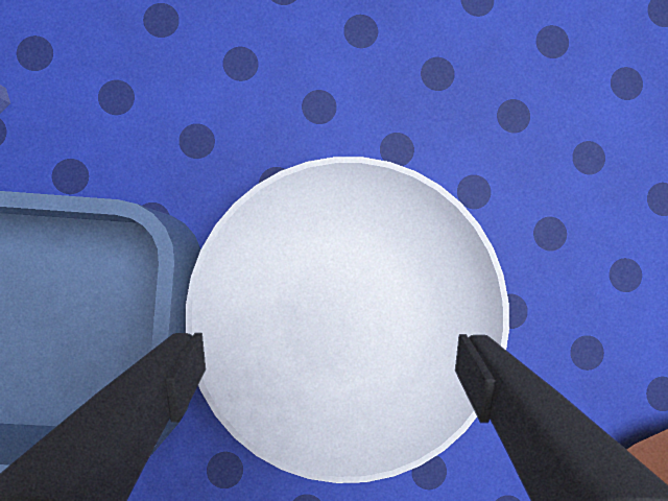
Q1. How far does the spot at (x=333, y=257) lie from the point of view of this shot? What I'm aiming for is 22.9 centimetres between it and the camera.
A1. 23.5 centimetres

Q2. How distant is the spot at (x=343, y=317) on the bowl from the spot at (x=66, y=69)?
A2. 21.2 centimetres

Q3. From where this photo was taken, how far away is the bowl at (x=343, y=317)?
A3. 23.4 centimetres

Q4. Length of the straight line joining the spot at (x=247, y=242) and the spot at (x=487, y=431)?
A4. 17.5 centimetres

